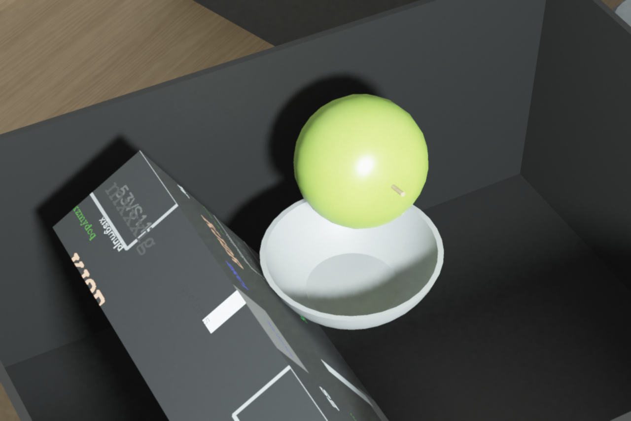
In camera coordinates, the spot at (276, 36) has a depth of 112 centimeters.
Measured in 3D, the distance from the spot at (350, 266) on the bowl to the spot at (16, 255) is 18 centimeters.
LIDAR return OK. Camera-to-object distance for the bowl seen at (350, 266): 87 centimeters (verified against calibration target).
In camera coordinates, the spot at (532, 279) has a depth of 96 centimeters.
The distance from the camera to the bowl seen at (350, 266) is 87 centimeters.
